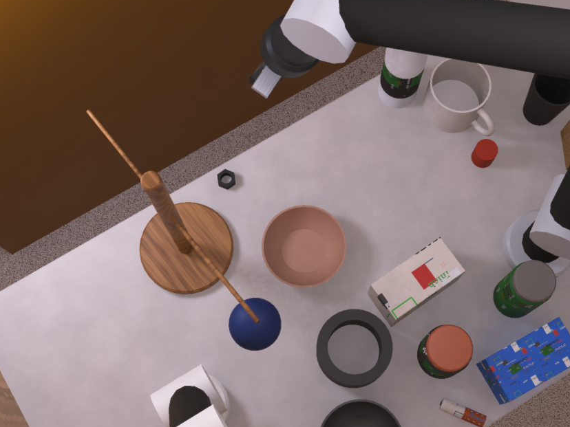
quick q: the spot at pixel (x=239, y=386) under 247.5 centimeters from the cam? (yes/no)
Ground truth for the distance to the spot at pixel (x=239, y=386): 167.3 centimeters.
Yes.
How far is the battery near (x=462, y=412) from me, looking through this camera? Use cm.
Approximately 163 centimeters.
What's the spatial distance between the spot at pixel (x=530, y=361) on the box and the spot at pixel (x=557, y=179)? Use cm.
Approximately 32.5 centimeters.
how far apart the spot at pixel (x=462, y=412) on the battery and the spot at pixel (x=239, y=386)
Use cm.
Approximately 40.3 centimeters.
